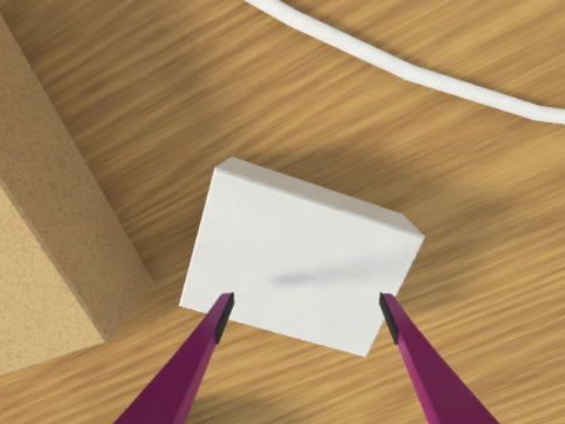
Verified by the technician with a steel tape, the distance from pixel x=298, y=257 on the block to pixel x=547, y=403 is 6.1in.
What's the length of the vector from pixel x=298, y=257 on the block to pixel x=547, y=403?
I get 6.1in.
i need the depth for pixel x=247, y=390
The camera is 5.9in from pixel x=247, y=390.
